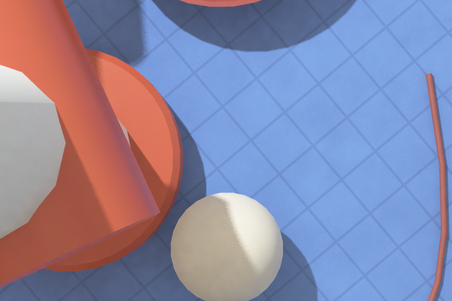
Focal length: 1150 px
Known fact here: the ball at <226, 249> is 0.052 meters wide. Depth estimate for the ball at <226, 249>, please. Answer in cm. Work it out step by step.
Physical size = 5.2 cm (given)
Edges: (176, 273), (276, 224)
Apparent size = sqrt((276 - 176)^2 + (273 - 224)^2) = 111 px
Distance = focal length * physical size / apparent size = 1150 * 5.2 / 111 = 53.9 cm
